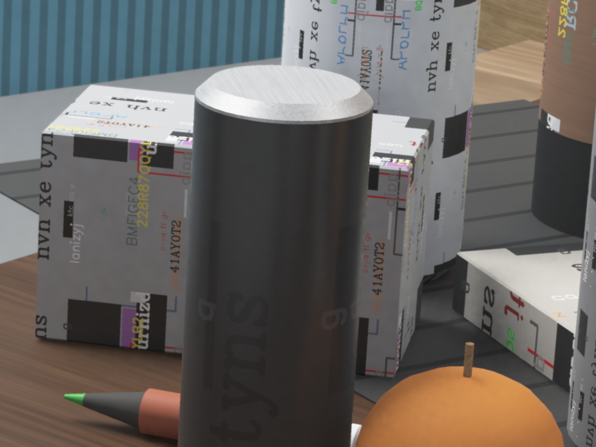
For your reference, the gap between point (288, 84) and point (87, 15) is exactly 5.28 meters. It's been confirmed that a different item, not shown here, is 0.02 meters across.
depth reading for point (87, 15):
6.35 meters
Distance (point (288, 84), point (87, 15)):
5.28 meters
